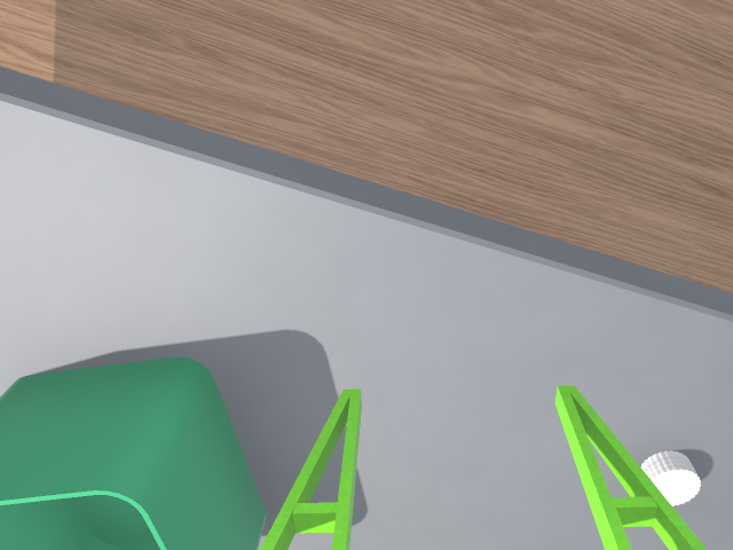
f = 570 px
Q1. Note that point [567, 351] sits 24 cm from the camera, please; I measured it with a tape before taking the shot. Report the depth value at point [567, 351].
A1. It's 24 cm away.

